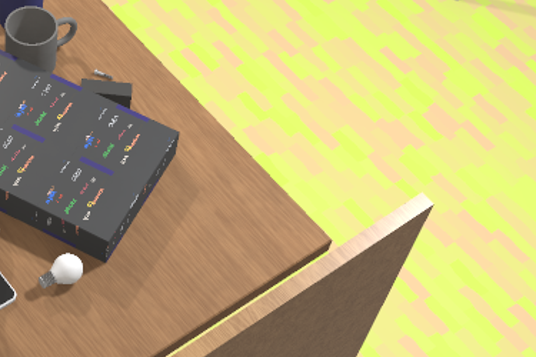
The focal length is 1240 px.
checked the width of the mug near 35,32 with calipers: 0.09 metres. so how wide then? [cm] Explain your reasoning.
Actual span = 9.0 cm (as stated)
There's nothing to calculate: the width is 9.0 cm.
